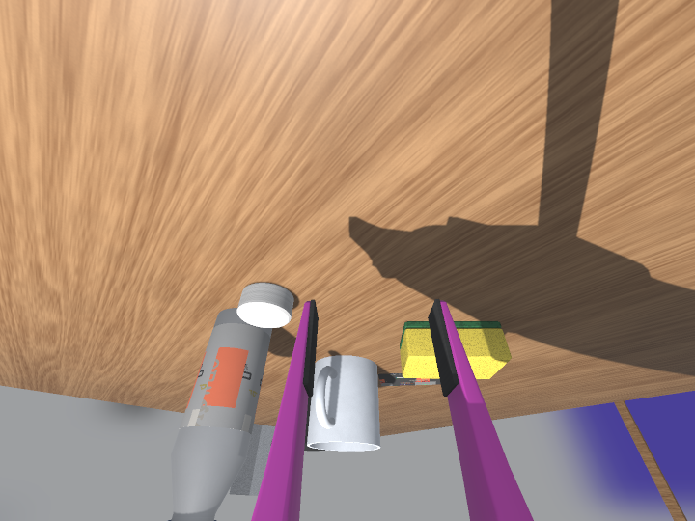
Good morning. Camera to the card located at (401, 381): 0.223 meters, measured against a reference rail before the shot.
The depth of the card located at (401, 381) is 0.223 meters.
